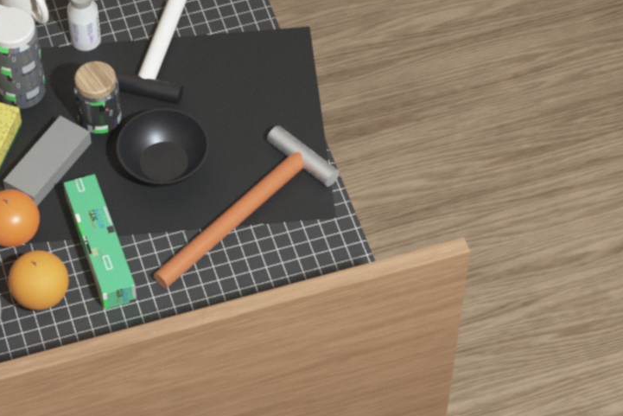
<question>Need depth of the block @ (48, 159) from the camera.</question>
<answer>Around 2.86 m.</answer>
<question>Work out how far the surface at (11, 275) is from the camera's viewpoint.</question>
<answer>Around 2.72 m.</answer>
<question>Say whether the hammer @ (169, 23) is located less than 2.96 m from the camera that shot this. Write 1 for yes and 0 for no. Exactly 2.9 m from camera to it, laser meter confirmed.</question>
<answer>1.</answer>
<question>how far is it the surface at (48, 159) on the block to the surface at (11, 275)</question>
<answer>Around 0.2 m.</answer>
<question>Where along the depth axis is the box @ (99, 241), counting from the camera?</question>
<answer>Around 2.68 m.</answer>
